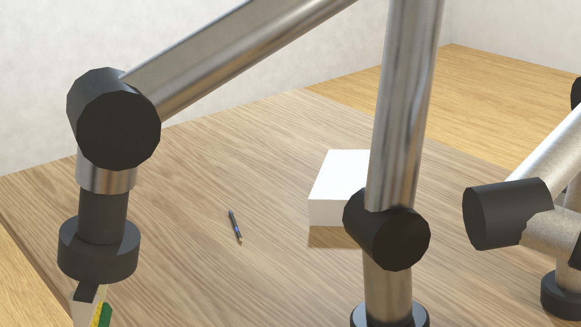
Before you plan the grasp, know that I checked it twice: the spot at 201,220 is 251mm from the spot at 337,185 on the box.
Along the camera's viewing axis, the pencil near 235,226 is 1368mm out.
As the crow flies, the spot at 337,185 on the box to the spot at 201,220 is 251mm.
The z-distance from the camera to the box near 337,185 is 1377mm.
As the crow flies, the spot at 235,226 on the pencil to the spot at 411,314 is 430mm.
